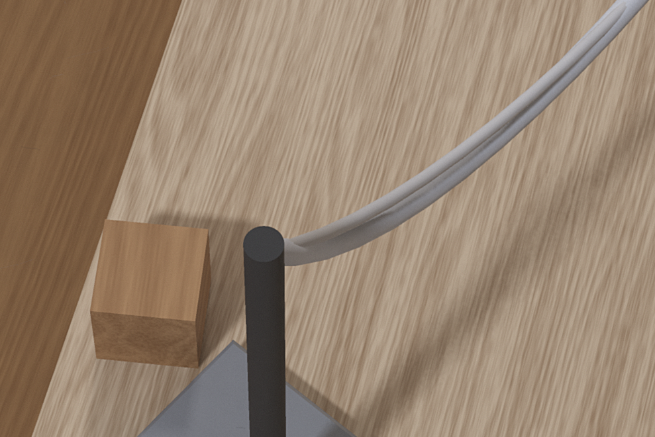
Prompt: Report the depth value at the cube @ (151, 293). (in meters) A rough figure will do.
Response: 1.12

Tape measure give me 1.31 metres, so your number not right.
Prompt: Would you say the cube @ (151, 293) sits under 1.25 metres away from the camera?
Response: no

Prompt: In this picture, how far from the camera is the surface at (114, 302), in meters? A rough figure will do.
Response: 1.31

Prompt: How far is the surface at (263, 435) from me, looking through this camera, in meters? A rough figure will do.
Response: 1.2

